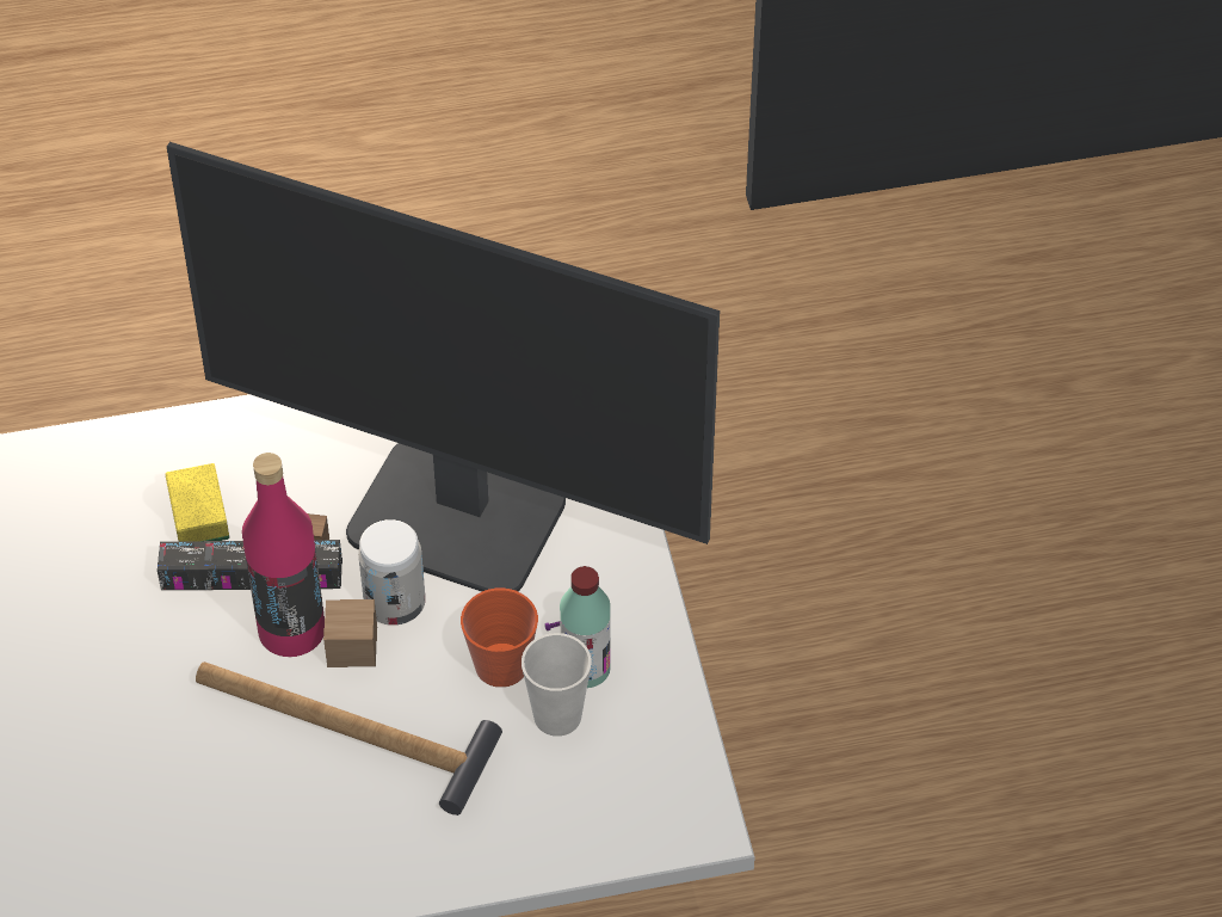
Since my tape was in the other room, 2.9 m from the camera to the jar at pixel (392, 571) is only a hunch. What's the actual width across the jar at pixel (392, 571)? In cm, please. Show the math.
Depth ≈ 325.5 cm
Endpoints: (360, 575), (423, 568)
Span in the image = sqrt((423 - 360)^2 + (575 - 568)^2) = 63 px
Focal length ≈ 2950 px
Actual span = depth * span in the image / focal length = 325.5 * 63 / 2950 = 7.0 cm
